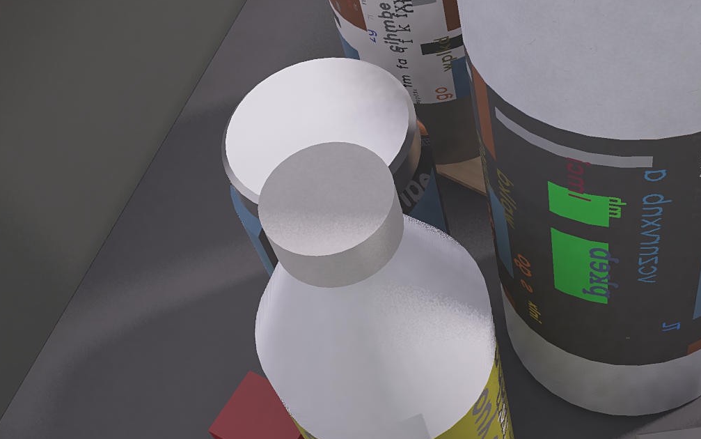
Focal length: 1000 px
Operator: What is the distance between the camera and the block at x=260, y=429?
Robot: 36.2 cm
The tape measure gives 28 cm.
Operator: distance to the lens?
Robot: 28 cm
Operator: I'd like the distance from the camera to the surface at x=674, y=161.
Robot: 17.9 cm
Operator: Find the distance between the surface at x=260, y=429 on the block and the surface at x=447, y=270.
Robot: 11.4 cm
